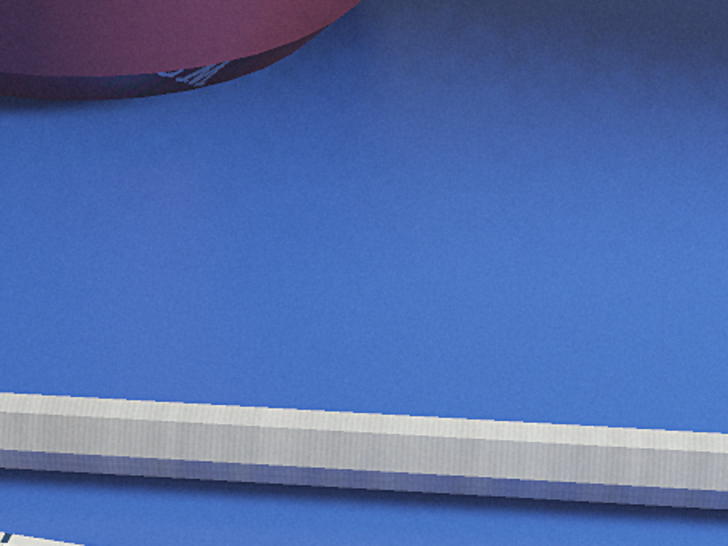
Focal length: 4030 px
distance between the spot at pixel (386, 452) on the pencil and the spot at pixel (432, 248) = 2.2 inches.
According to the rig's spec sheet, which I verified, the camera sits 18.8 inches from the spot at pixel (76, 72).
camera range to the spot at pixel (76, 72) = 18.8 inches.
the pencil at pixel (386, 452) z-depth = 15.9 inches.
